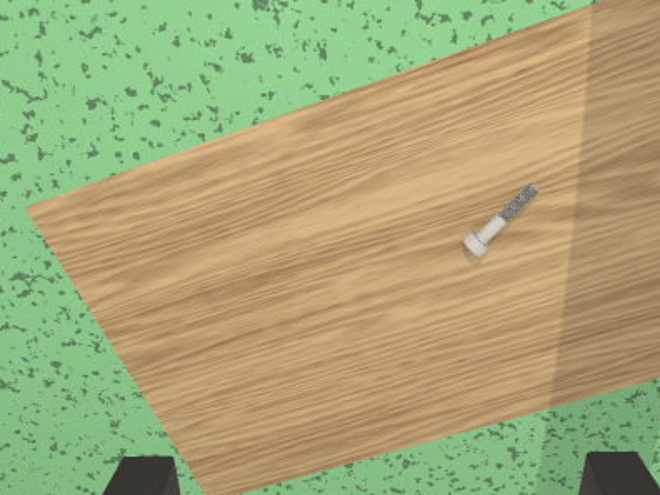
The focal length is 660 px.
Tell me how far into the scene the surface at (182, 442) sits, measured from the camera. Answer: ~0.474 metres.
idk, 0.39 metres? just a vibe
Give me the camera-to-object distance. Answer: ~0.474 metres.
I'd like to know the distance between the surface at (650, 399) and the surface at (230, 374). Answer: ~0.288 metres.
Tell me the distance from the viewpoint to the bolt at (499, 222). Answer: ~0.378 metres.
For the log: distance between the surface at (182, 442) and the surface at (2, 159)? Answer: ~0.223 metres.
